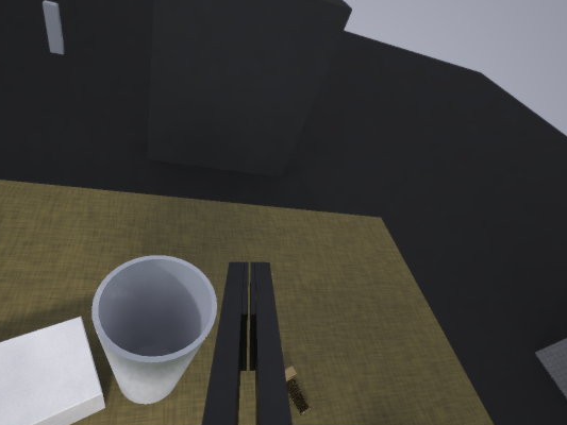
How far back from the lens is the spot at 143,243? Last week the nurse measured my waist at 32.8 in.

13 in

